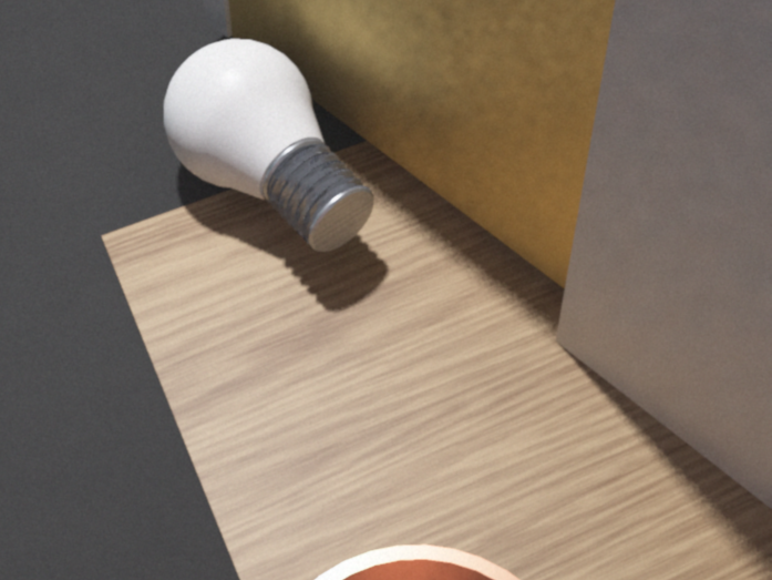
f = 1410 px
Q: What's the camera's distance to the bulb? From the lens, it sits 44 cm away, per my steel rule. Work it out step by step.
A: Depth ~ 44.0 cm, as given
No estimate is needed, so the answer is 44.0 cm.
